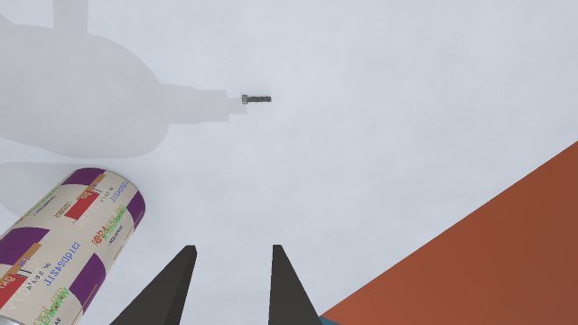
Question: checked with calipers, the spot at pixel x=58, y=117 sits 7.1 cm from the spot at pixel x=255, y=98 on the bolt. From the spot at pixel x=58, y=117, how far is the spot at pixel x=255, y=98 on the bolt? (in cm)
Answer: 7.1 cm

